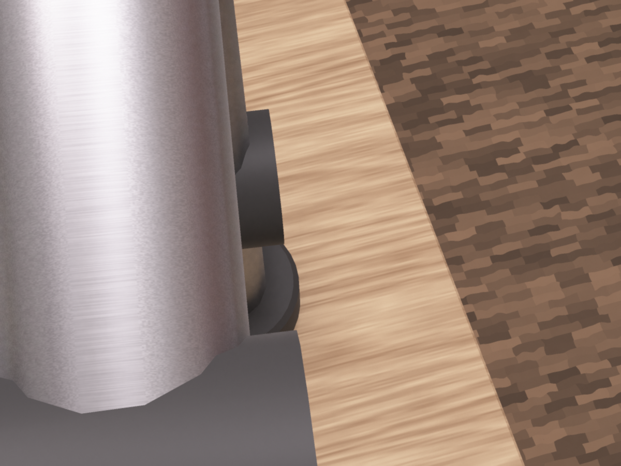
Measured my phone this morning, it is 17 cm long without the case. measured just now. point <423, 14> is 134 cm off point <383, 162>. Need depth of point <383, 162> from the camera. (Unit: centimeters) 107 cm.
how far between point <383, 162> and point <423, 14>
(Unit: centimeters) 134 cm.
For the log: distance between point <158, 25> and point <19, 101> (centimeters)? 4 cm.
